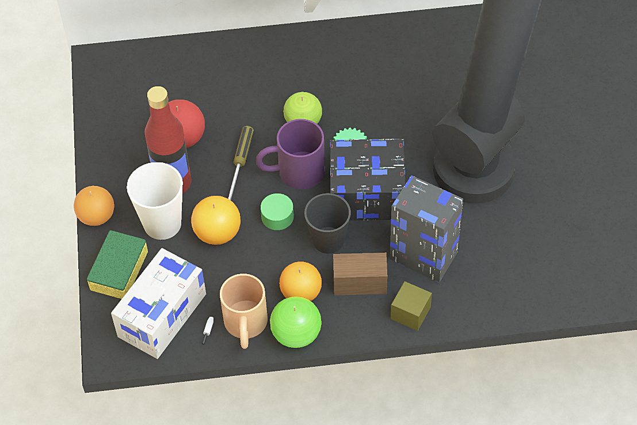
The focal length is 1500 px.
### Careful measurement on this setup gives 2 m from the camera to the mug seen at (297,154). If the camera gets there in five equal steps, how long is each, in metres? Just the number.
0.4

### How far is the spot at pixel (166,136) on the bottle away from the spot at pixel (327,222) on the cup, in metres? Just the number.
0.23

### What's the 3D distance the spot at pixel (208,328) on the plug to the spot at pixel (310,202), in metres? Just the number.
0.2

